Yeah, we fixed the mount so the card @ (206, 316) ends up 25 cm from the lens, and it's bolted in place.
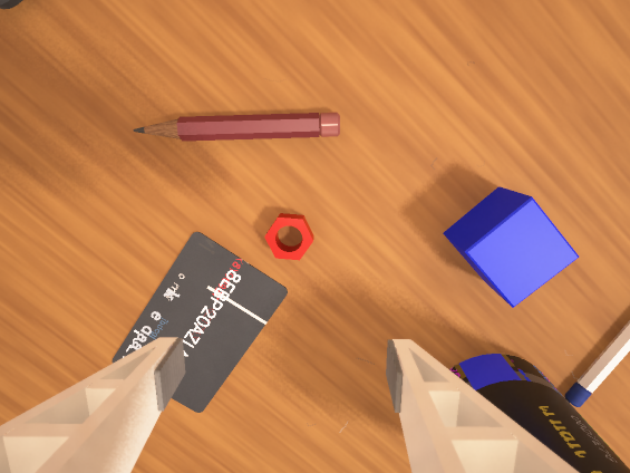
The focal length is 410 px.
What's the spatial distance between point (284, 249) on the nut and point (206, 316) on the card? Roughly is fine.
I get 7 cm.
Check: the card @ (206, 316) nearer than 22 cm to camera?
no
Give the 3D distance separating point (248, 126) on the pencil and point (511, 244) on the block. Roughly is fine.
14 cm
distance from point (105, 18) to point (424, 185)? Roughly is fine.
Straight line: 19 cm.
